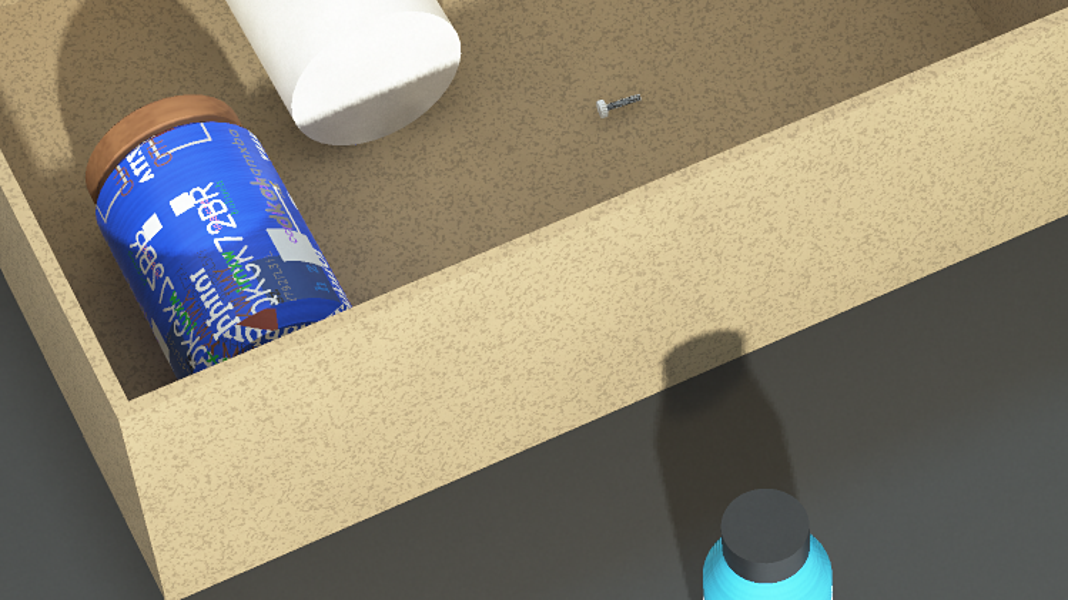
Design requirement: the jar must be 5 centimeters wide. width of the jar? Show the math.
Distance from the camera ≈ 153.9 cm
Edges: (121, 271), (284, 187)
Span in the image = √((284 − 121)² + (271 − 187)²) = 183 px
Focal length ≈ 4110 px
Real span = distance from the camera × span in the image ÷ focal length = 153.9 × 183 ÷ 4110 = 6.9 cm
